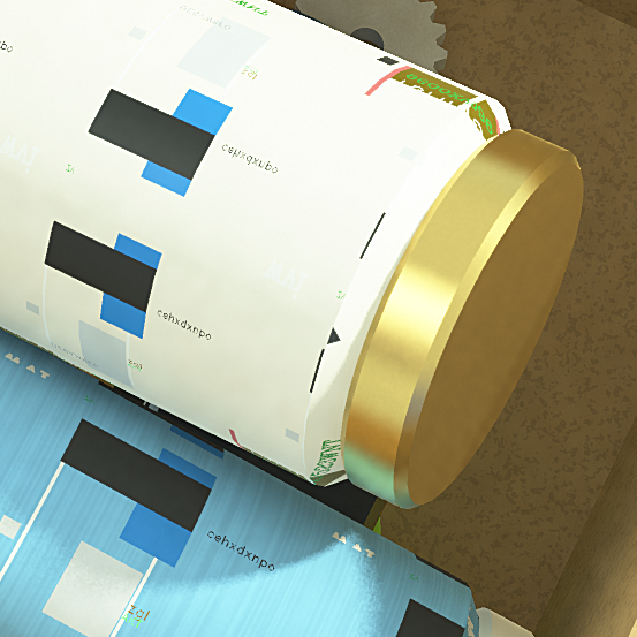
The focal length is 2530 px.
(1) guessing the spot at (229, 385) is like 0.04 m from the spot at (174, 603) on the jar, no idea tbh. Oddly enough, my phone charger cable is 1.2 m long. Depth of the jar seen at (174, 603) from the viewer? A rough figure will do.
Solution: about 0.51 m
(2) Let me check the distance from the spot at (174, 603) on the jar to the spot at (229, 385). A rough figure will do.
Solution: about 0.05 m
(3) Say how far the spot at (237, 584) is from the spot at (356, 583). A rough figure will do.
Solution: about 0.03 m
